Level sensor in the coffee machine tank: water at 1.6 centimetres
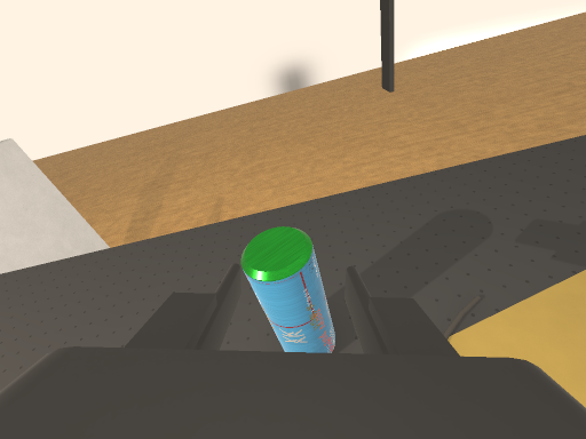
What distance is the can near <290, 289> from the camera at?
I'd estimate 17.7 centimetres.
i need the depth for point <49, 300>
Its depth is about 41.4 centimetres.
